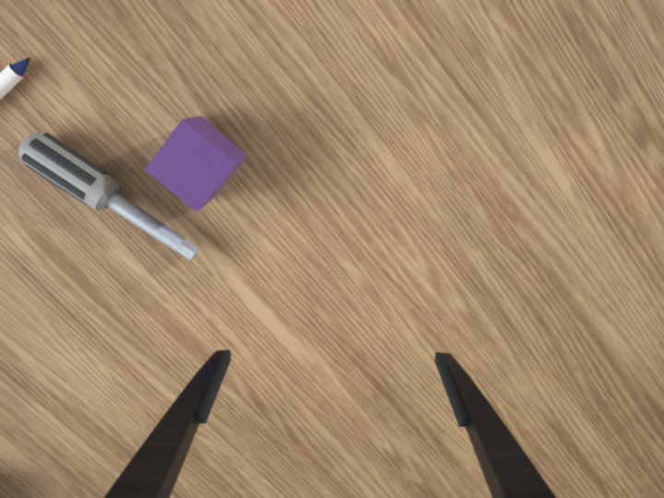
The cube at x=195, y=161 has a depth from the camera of 0.23 m.
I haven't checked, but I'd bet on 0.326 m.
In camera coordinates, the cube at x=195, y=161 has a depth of 0.23 m.
